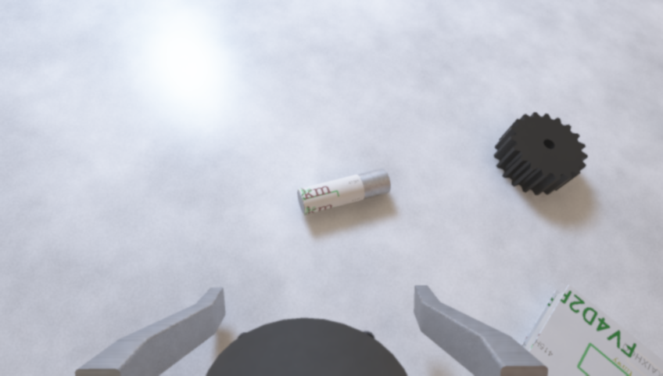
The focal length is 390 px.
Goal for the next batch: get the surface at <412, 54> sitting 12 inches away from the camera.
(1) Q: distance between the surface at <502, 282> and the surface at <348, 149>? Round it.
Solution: I get 4 inches.
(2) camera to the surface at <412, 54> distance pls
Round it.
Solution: I'd estimate 11 inches.
